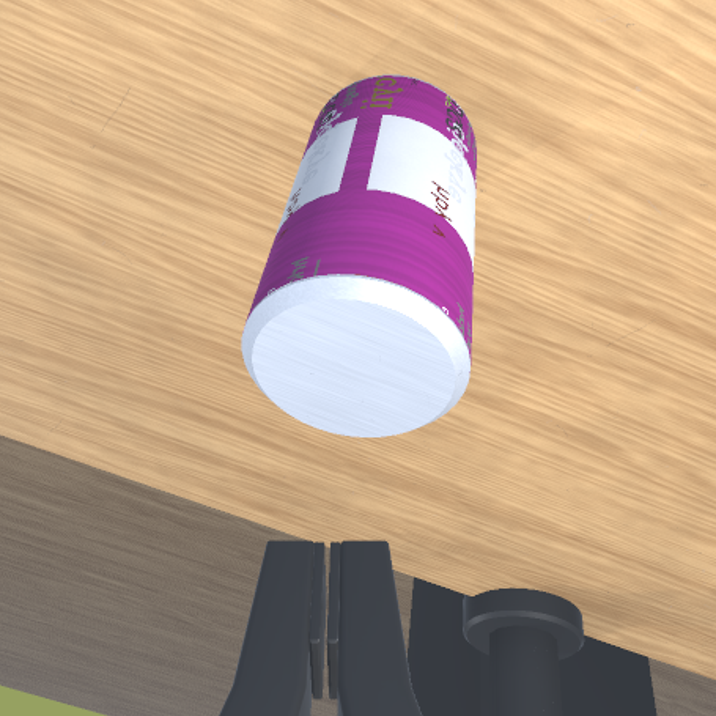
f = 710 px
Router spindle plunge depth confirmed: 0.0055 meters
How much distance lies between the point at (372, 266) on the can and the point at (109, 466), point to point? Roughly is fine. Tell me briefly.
They're about 0.37 meters apart.
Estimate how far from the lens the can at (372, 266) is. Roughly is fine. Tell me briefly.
That's 0.18 meters.
